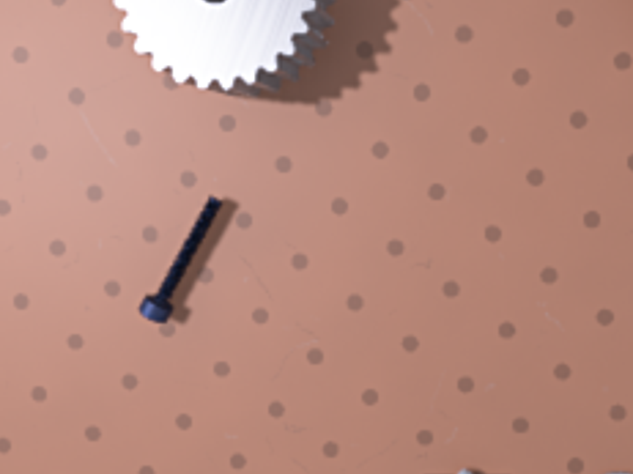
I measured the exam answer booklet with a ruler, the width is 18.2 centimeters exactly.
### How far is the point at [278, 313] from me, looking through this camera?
approximately 20.3 centimeters

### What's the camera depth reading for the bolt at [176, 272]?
approximately 20.2 centimeters

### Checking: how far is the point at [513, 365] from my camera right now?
approximately 19.1 centimeters

